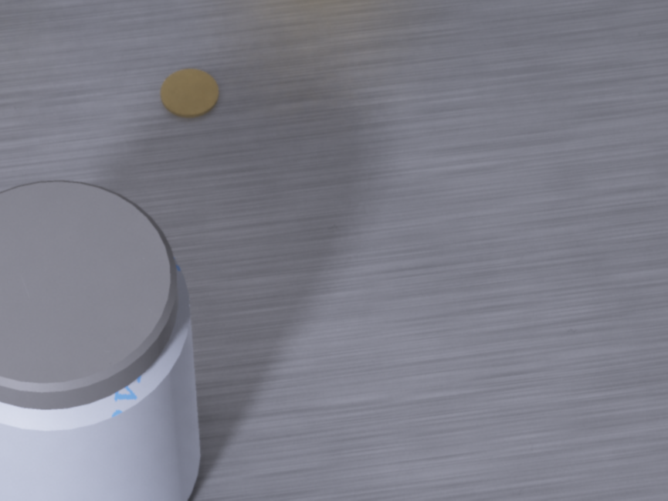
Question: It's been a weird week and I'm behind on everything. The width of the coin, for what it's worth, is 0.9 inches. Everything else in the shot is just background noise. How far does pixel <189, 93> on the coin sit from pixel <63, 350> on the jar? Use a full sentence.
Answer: In the real scene, pixel <63, 350> on the jar and pixel <189, 93> on the coin are separated by 9 inches, point to point.

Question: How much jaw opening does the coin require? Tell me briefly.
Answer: The true width of the coin is 0.9 inches.

